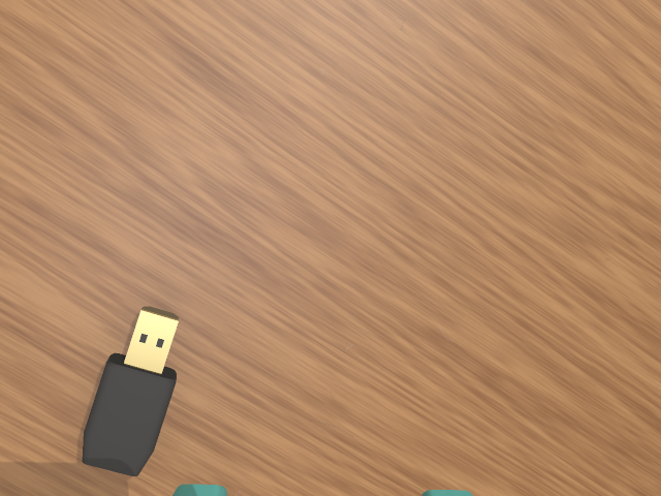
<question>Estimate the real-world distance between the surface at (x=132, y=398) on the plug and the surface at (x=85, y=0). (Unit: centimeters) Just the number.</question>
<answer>8.4</answer>
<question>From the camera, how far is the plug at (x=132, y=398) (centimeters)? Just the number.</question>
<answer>15.2</answer>
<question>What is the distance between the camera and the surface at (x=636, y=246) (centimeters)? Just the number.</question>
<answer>18.3</answer>
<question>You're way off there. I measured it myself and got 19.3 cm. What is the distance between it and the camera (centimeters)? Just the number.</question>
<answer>19.3</answer>
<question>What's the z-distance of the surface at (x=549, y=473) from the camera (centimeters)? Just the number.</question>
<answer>19.2</answer>
